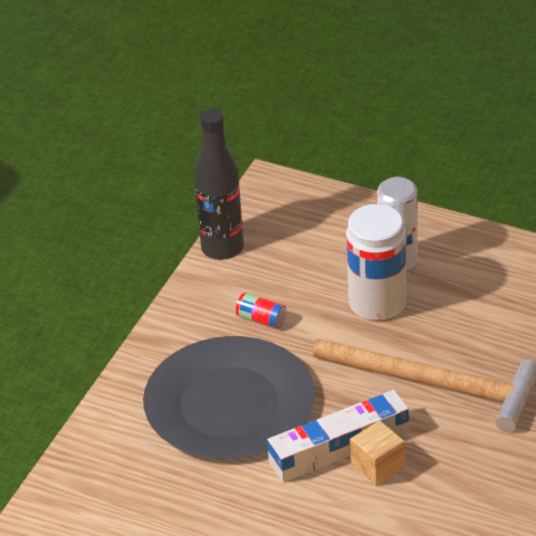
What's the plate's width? 0.22 m.
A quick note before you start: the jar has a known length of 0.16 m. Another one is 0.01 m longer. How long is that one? 0.17 m.
